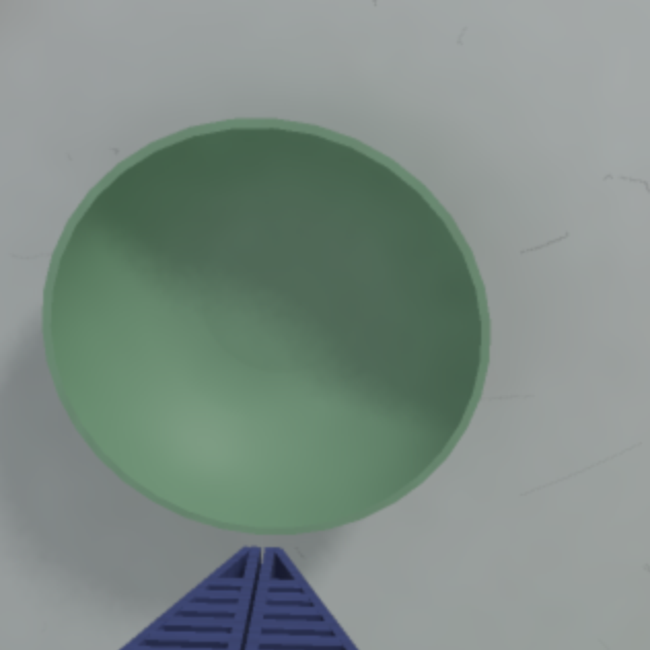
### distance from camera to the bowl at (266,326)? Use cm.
roughly 30.4 centimeters

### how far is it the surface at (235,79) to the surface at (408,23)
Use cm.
roughly 6.3 centimeters

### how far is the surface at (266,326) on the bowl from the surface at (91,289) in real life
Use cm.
roughly 6.6 centimeters

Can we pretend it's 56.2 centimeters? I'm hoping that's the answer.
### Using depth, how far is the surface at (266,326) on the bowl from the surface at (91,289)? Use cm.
roughly 6.6 centimeters

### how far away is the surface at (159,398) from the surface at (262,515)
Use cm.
roughly 5.8 centimeters

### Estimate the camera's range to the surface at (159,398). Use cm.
roughly 30.4 centimeters

